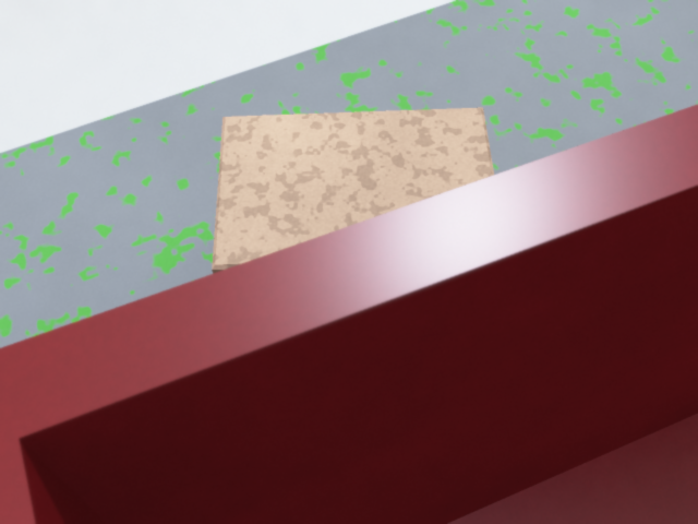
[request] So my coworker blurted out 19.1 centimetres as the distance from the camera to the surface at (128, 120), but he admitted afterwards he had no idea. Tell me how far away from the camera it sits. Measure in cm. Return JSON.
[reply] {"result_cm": 25.9}
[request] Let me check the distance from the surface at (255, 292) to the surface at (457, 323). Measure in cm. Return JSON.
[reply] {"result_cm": 2.6}
